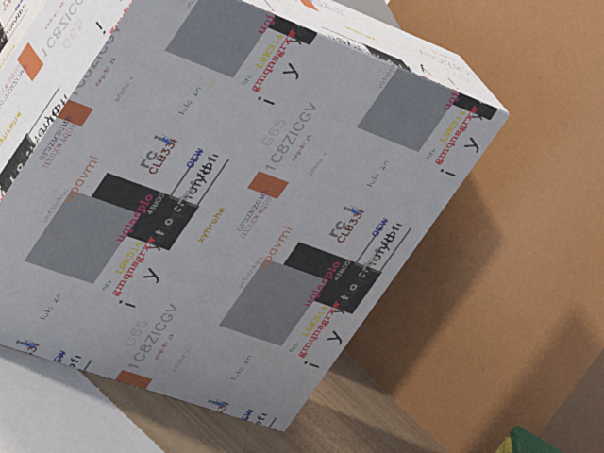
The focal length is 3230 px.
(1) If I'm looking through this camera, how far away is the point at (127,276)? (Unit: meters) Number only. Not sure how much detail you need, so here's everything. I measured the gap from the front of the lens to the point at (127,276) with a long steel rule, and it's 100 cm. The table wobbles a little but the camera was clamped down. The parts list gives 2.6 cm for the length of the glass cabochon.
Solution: 1
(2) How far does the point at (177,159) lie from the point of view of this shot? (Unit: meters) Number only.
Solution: 0.98
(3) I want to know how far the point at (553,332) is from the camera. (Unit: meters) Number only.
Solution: 1.13
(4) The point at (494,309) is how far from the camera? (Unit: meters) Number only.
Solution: 1.14
